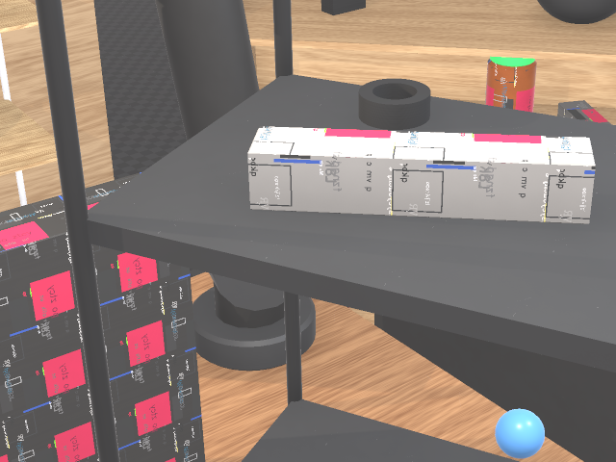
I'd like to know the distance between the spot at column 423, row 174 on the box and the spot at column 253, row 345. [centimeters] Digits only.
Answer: 47.3
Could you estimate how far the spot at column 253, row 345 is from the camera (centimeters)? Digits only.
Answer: 109.7
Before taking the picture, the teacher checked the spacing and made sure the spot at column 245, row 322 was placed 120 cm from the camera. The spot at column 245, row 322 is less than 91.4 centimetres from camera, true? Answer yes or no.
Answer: no
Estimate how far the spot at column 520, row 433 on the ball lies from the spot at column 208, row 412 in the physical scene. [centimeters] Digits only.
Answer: 31.1
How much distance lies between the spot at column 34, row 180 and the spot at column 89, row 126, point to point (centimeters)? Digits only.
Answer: 16
